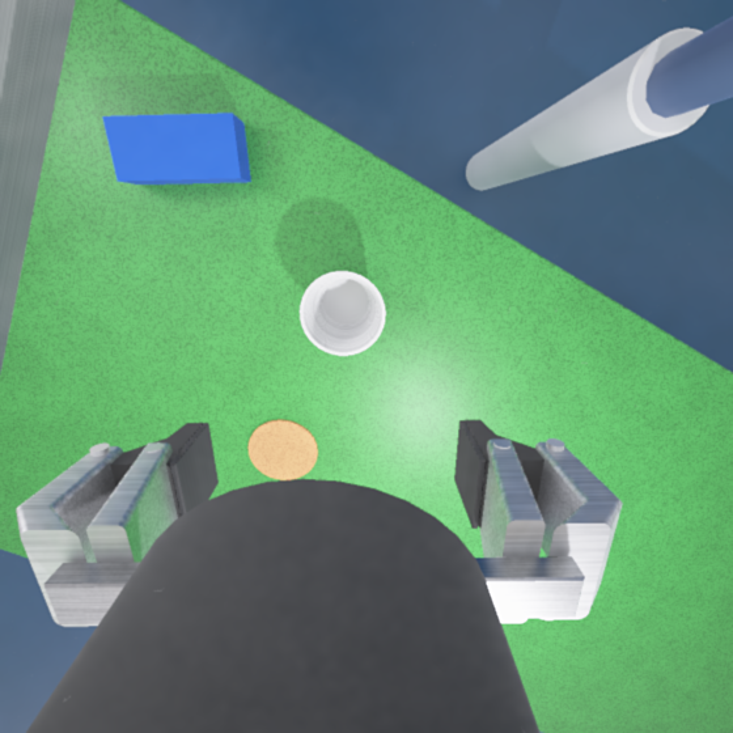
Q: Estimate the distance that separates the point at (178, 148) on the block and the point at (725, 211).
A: about 1333 mm
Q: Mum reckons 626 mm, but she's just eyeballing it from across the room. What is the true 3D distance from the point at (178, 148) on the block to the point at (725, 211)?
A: about 1333 mm
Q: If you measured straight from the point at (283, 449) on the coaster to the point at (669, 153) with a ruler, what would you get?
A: about 1192 mm
